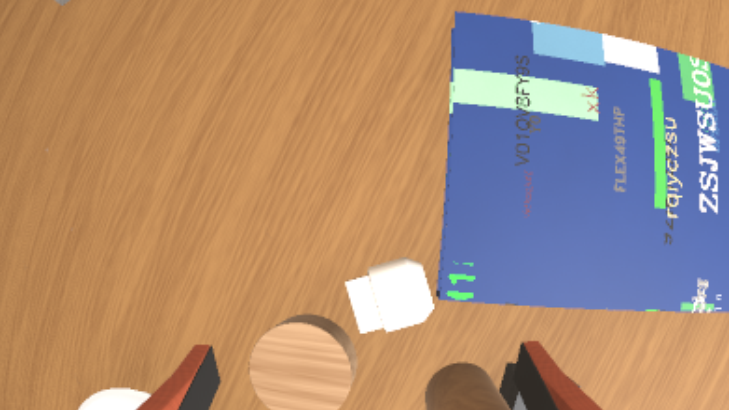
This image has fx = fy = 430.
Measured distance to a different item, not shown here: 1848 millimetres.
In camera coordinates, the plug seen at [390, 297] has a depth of 172 millimetres.
